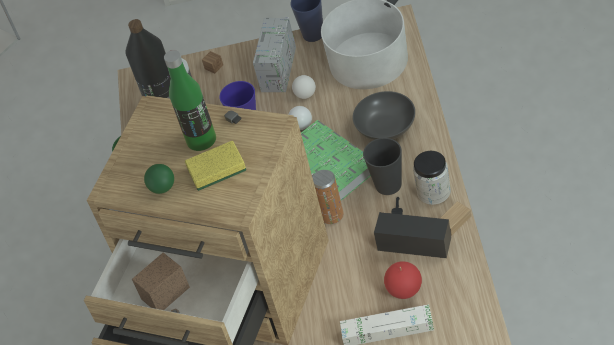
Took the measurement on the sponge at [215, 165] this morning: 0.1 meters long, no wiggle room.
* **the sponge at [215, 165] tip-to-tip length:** 0.1 meters
